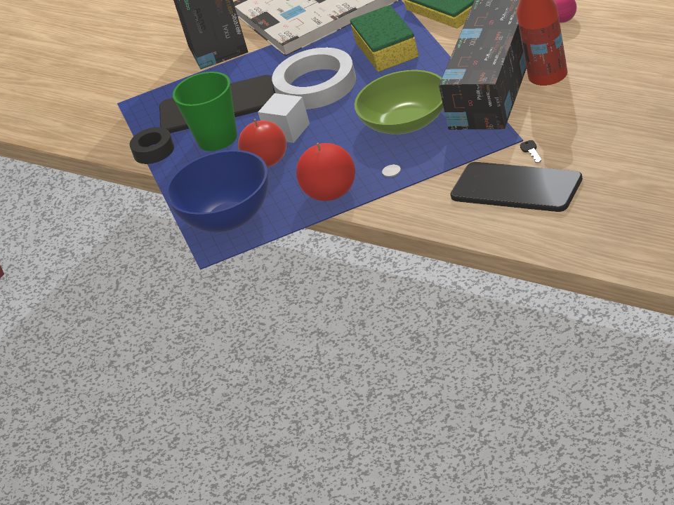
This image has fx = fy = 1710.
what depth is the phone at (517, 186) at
Depth: 199 cm.
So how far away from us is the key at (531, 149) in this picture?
Somewhere near 205 cm.
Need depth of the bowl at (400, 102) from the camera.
Close to 219 cm.
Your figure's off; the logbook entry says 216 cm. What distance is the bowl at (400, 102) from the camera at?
You said it's 216 cm.
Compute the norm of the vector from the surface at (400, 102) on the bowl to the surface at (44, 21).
Straight line: 66 cm.
